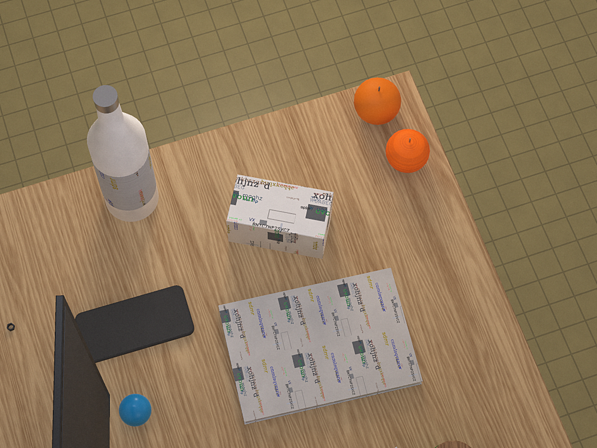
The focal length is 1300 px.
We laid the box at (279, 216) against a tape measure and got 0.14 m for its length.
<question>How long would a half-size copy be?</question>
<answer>0.07 m</answer>
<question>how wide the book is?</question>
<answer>0.17 m</answer>
